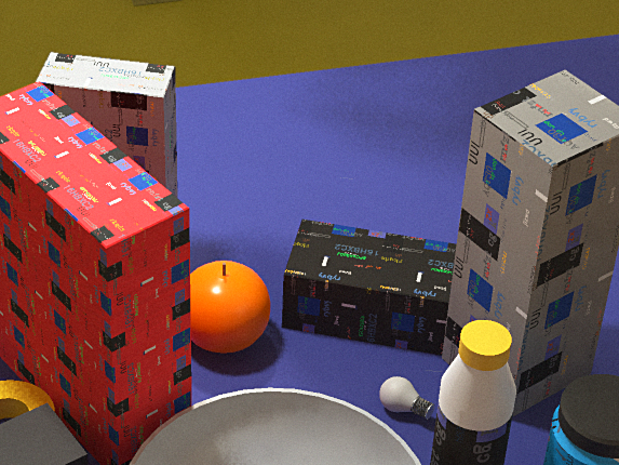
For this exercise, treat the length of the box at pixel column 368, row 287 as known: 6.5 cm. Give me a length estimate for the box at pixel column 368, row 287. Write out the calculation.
True span ≈ 6.5 cm (given)
There's nothing to calculate: the length is 6.5 cm.
